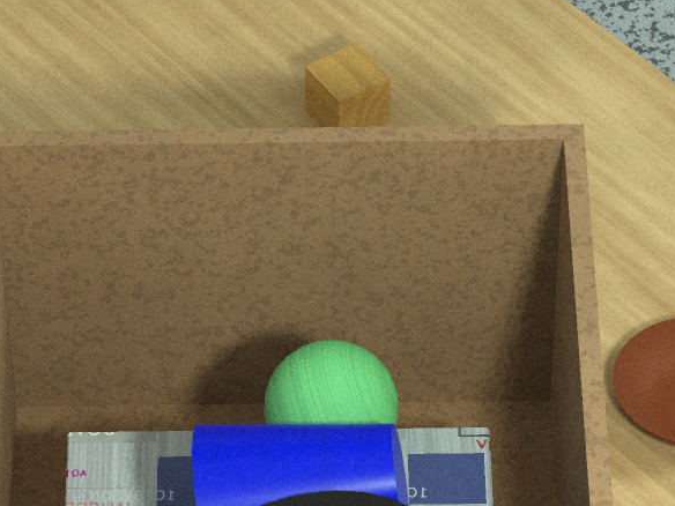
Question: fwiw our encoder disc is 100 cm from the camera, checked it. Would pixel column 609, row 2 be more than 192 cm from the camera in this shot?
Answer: Yes.

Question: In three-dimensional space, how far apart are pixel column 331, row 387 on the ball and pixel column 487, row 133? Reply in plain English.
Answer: From pixel column 331, row 387 on the ball to pixel column 487, row 133 it is 13 cm.

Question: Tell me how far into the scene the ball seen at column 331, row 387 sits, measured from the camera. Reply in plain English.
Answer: The distance between the lens and the ball seen at column 331, row 387 is 178 cm.

